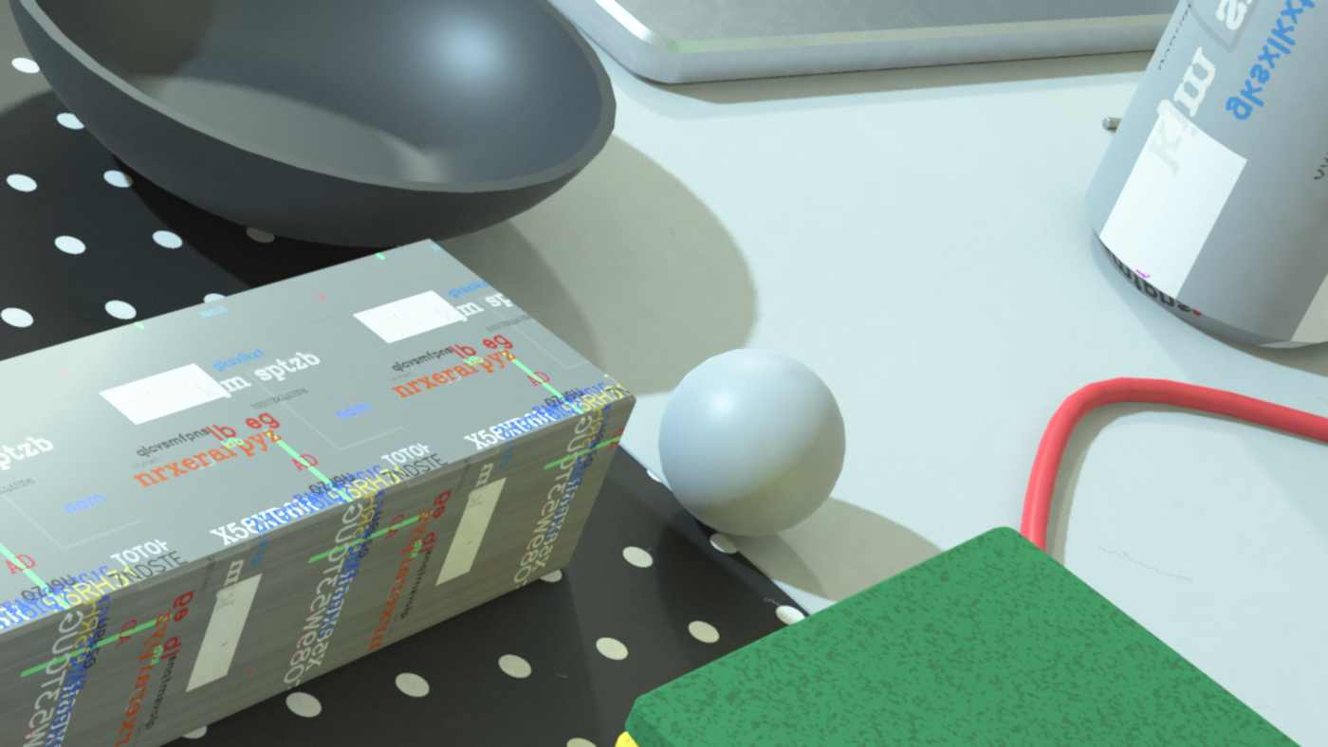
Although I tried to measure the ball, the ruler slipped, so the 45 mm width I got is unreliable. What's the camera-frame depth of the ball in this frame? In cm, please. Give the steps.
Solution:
Real span ≈ 3.3 cm
Opposite edges: (660, 429), (844, 455)
Apparent span = √((844 - 660)² + (455 - 429)²) = 186 px
Focal length ≈ 2910 px
Depth = focal length · real span / apparent span = 2910 · 3.3 / 186 = 51.6 cm
